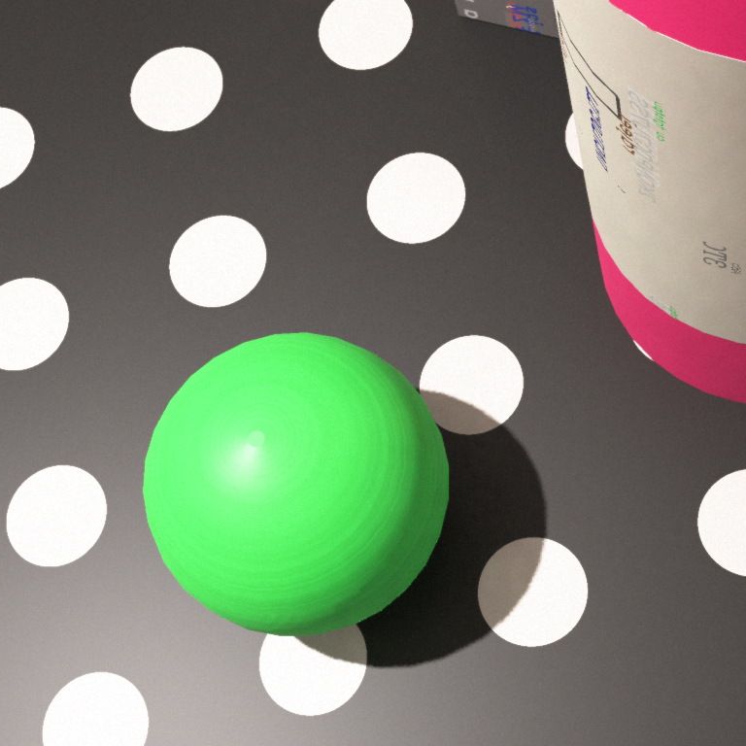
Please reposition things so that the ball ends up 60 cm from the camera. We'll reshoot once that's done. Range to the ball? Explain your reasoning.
Actual size ≈ 6.4 cm
Edge pixels: (160, 552), (431, 417)
Size in pixels = sqrt((431 - 160)^2 + (552 - 417)^2) = 303 px
Focal length ≈ 1550 px
Depth = focal length * actual size / size in pixels = 1550 * 6.4 / 303 = 32.7 cm
